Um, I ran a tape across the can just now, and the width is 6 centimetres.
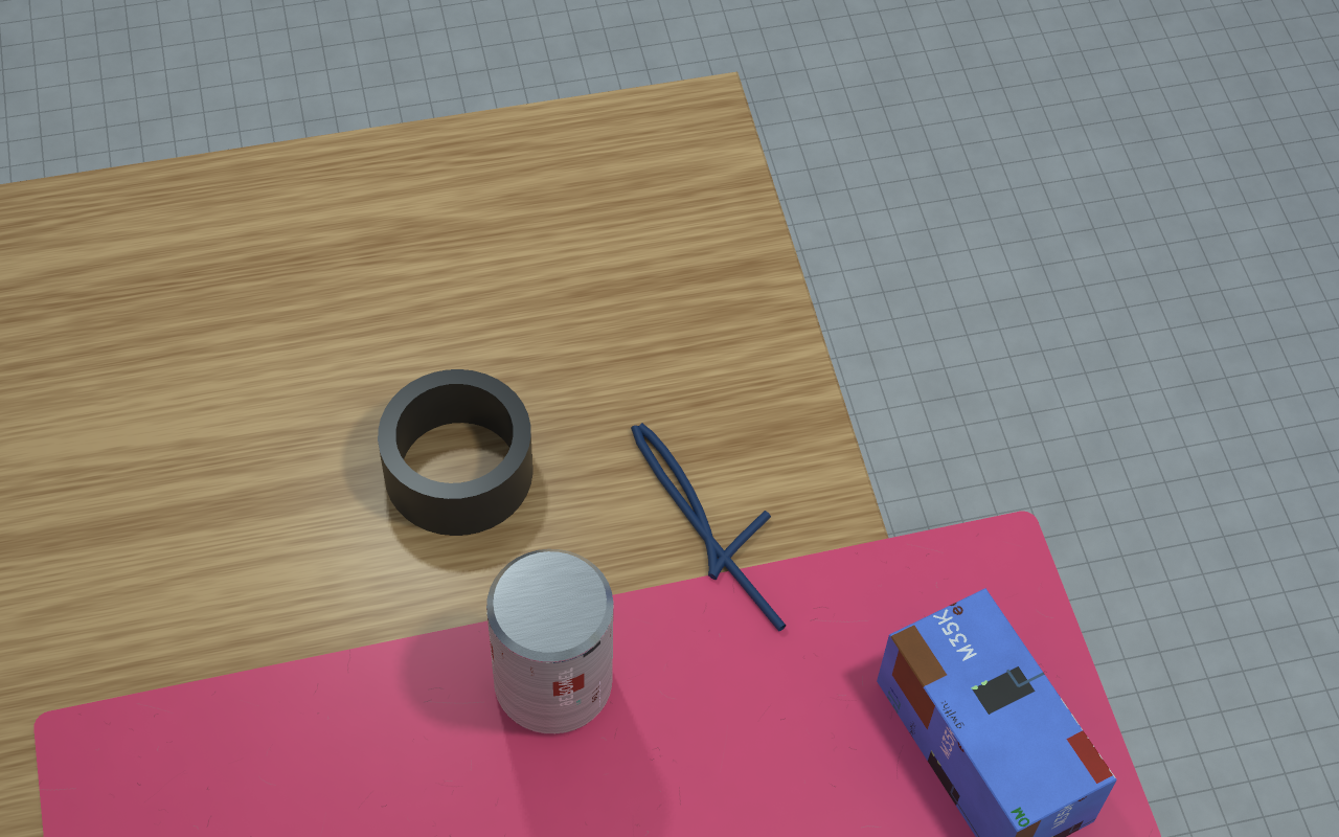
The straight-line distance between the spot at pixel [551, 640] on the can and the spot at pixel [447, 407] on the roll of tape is 21 centimetres.
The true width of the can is 6 centimetres.
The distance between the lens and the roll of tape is 116 centimetres.
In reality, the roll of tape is 8 centimetres wide.
